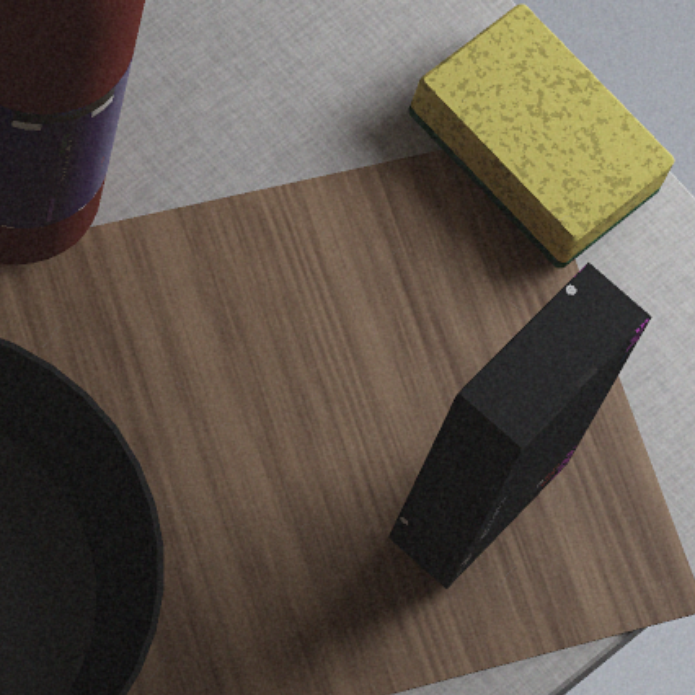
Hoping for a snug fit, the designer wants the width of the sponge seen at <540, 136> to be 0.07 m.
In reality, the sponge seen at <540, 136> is 0.08 m wide.
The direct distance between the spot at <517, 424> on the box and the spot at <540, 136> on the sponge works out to 0.26 m.
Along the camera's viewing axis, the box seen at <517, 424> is 1.57 m out.
